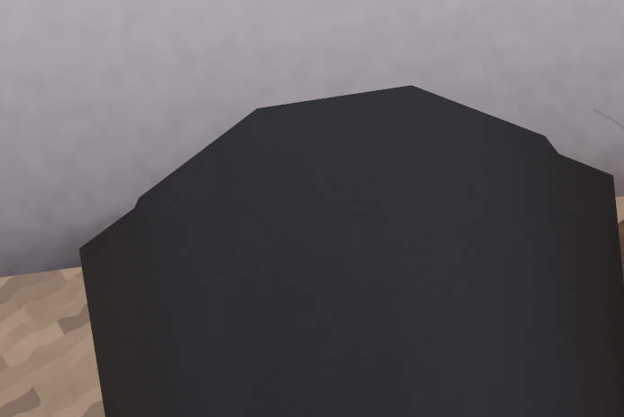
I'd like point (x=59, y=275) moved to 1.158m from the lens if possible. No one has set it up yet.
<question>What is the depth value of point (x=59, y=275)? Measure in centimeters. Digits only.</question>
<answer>126.9</answer>
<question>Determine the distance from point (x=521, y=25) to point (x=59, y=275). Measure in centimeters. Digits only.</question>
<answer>120.6</answer>
